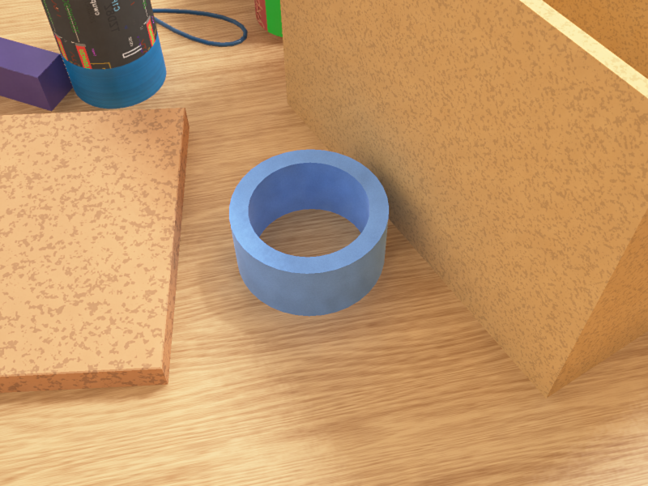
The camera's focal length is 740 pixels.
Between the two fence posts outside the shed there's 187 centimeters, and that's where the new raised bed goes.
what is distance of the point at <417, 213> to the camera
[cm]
48
